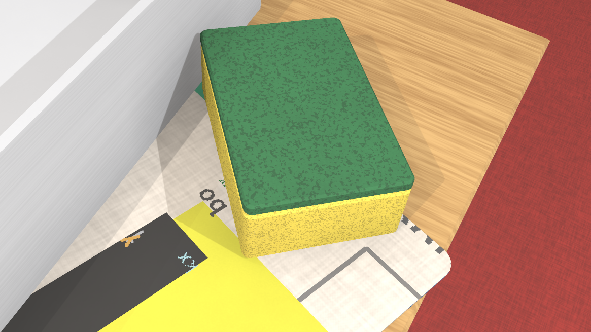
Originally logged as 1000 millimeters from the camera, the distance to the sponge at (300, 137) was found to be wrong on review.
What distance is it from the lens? 273 millimeters
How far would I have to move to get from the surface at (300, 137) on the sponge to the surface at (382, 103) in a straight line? 90 millimeters
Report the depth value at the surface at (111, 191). 292 millimeters
